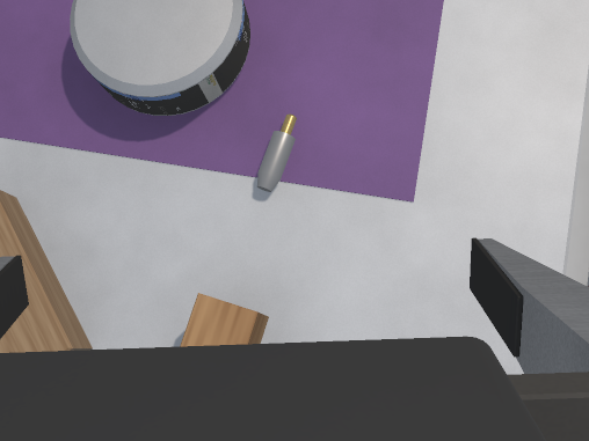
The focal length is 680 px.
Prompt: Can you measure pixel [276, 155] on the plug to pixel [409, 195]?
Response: About 2.6 inches

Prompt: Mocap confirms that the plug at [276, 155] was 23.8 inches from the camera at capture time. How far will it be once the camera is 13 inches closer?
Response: 10.8 inches

